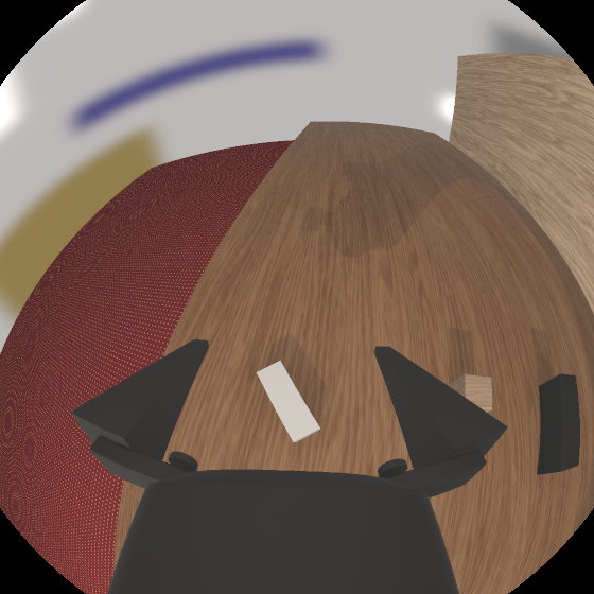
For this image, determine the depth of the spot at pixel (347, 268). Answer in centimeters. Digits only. 25.2
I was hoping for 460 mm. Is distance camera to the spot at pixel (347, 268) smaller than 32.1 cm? yes
